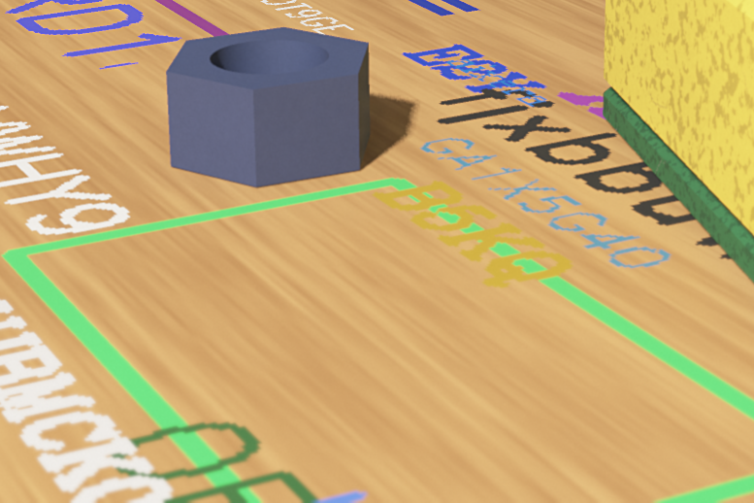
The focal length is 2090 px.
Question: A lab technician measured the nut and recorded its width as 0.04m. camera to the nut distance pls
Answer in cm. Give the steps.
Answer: Real span: about 4.0 cm (your figure)
Endpoints: (168, 112), (369, 102)
Span in pixels = sqrt((369 - 168)^2 + (112 - 102)^2) = 201 px
Depth = focal length * real span / span in pixels = 2090 * 4.0 / 201 = 41.6 cm
